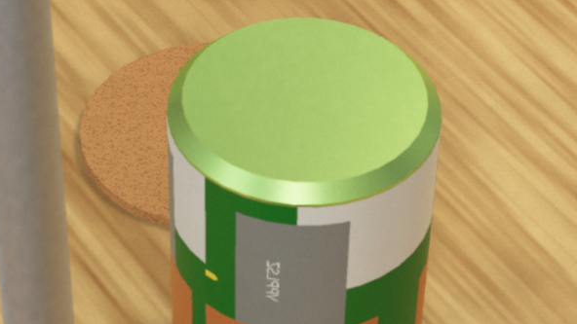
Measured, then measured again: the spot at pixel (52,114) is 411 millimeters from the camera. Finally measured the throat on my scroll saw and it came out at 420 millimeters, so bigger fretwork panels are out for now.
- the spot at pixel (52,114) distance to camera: 411 millimeters
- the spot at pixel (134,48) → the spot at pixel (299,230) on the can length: 270 millimeters
